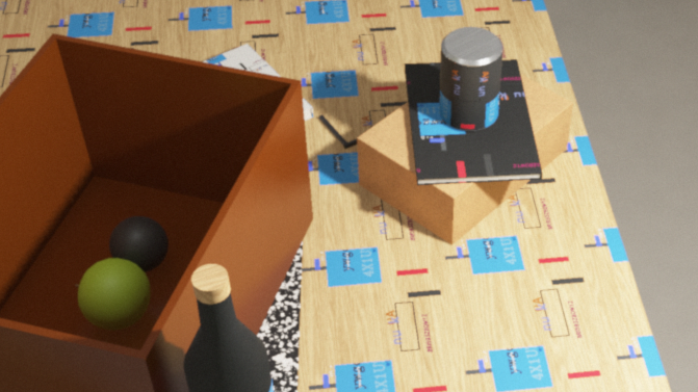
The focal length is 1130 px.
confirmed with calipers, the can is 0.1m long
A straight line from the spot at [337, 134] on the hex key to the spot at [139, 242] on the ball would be 0.27m long.
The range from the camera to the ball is 1.04m.
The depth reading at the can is 1.08m.
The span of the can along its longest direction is 0.1m.
